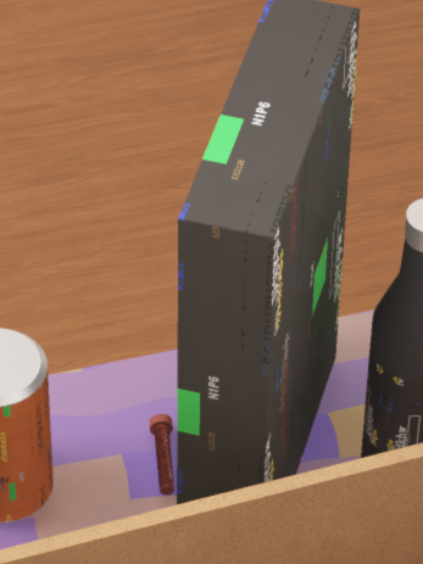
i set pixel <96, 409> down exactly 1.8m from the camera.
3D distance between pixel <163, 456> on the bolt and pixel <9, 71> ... 1.4m
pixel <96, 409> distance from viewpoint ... 1.8m
